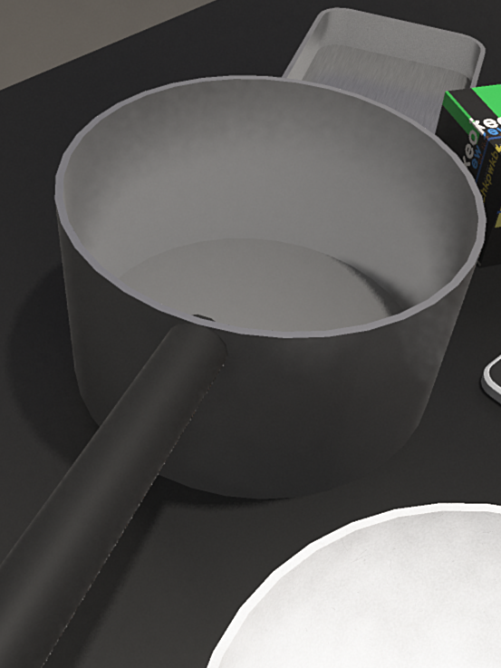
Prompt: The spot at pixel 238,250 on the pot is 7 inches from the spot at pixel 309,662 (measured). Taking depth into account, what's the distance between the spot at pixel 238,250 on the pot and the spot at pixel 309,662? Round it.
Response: 7 inches

